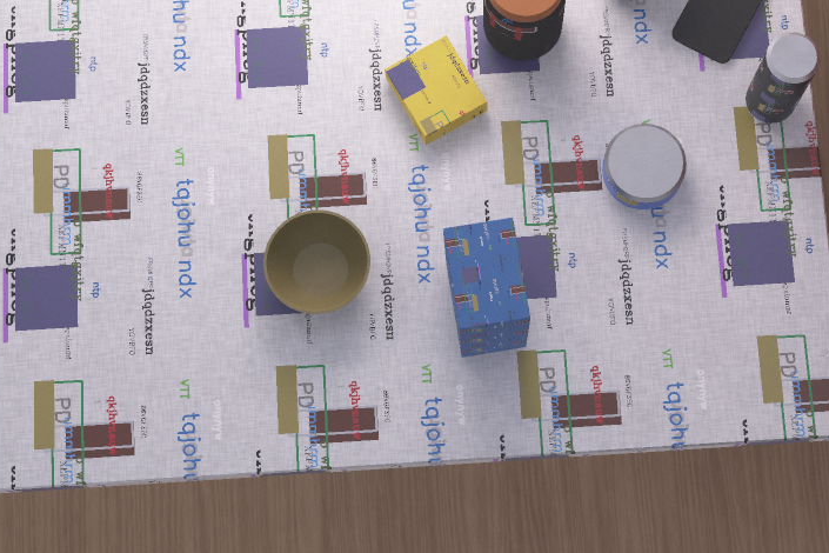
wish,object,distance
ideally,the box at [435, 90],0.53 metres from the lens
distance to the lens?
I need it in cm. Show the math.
Actual size: about 7.7 cm
Edge pixels: (405, 108), (467, 70)
Size in pixels = sqrt((467 - 405)^2 + (108 - 70)^2) = 73 px
Focal length: about 1600 px
Distance from the camera = focal length * actual size / size in pixels = 1600 * 7.7 / 73 = 168.8 cm
